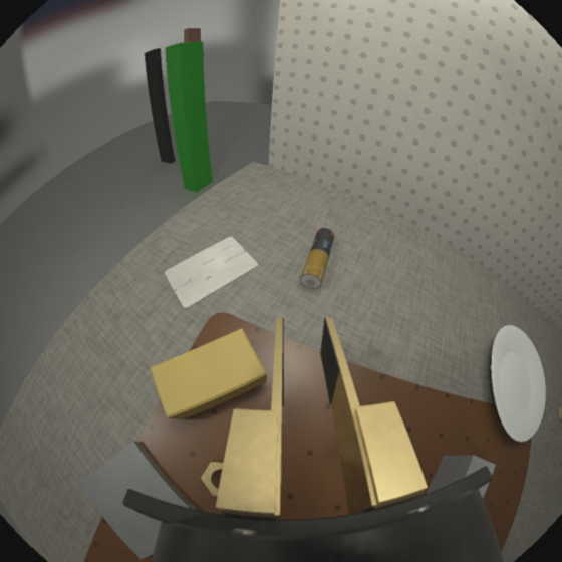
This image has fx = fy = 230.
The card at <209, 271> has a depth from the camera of 22 centimeters.
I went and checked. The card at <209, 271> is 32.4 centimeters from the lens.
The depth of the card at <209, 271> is 32.4 centimeters.
